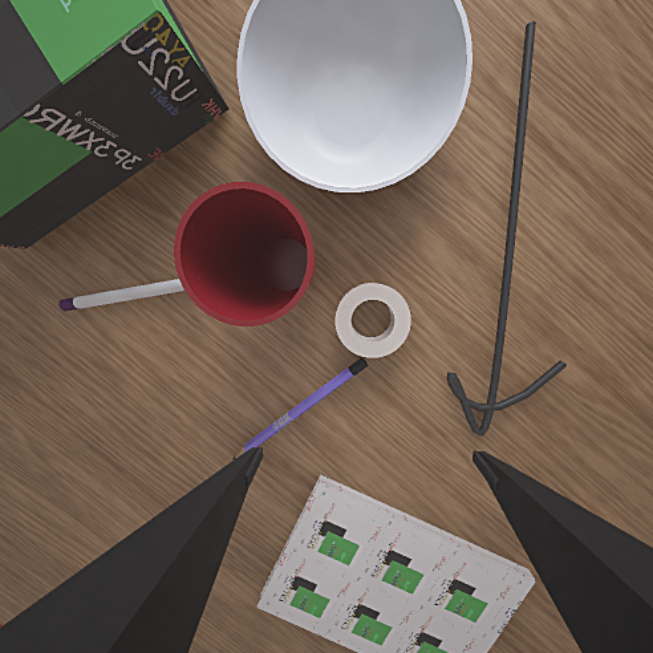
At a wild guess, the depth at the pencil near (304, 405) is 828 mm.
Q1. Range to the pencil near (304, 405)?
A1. Around 246 mm.

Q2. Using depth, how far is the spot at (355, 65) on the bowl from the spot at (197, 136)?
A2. Around 126 mm.

